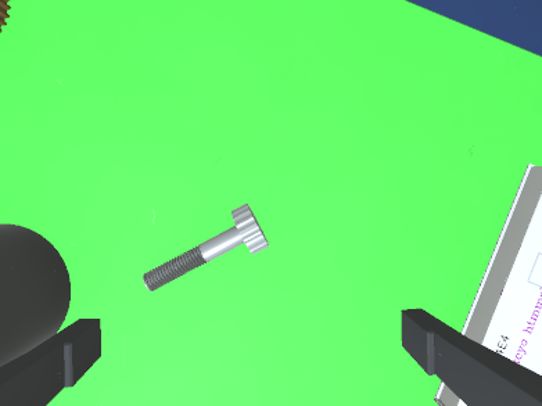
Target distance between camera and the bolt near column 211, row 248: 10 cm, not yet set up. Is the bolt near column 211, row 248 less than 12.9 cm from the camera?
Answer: No.
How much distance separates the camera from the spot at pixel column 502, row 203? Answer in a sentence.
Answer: The depth of the spot at pixel column 502, row 203 is 22.1 cm.
